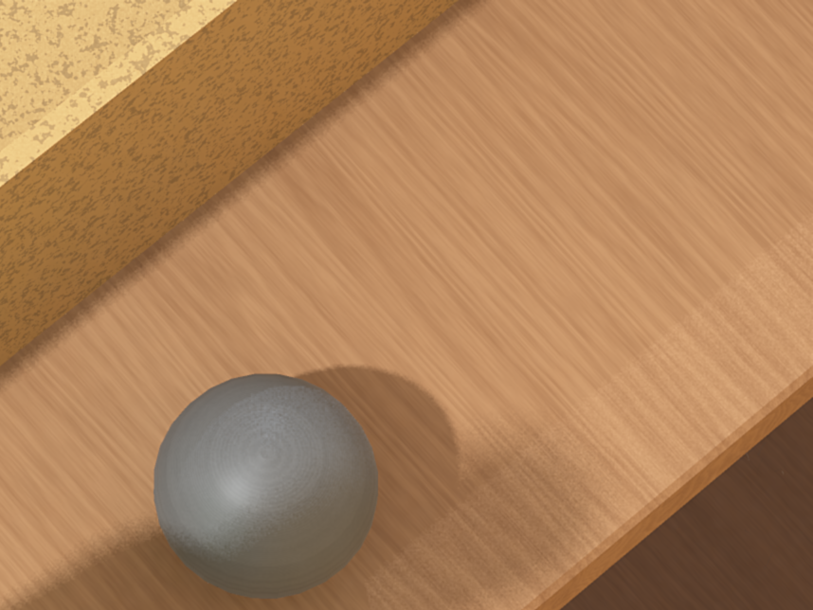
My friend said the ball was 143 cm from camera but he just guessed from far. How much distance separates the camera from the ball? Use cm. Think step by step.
Actual size ≈ 5.6 cm
Edge pixels: (153, 486), (377, 486)
Apparent size = 377 − 153 = 224 px
Focal length ≈ 4510 px
Depth = focal length × actual size ÷ apparent size = 4510 × 5.6 ÷ 224 = 112.8 cm
